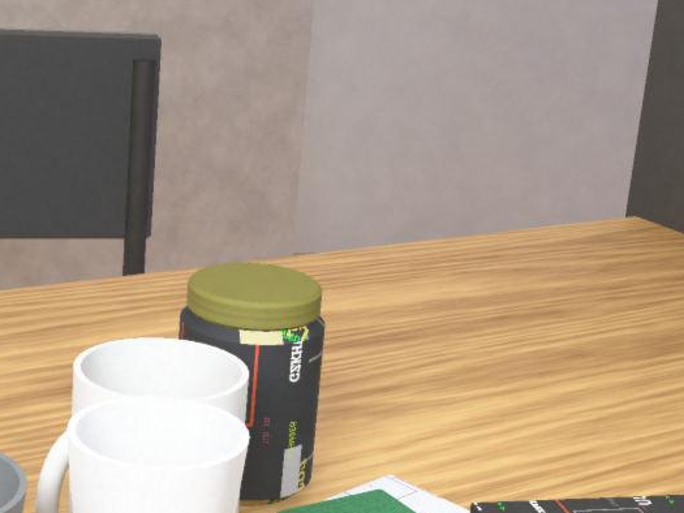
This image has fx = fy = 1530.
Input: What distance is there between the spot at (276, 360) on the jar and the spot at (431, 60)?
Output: 3.243 m
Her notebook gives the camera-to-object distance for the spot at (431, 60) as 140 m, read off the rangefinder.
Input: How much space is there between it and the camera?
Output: I think there's been a mix-up: it looks like 3.93 m, not 140 m.
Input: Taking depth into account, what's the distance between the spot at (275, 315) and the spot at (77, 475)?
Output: 0.19 m
